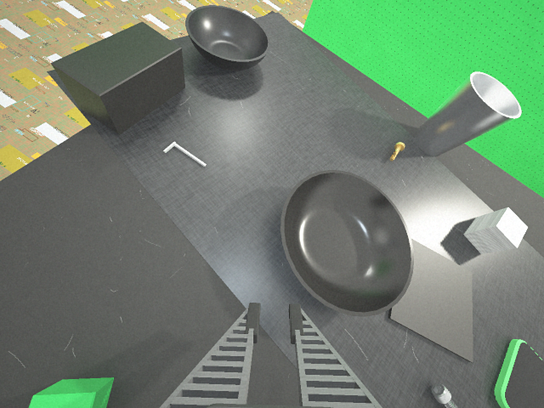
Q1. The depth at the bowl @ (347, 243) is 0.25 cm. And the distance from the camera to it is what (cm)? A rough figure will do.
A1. 0.25 cm can't be right. It looks like about 22 cm.

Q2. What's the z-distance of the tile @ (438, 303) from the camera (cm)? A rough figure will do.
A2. 22 cm

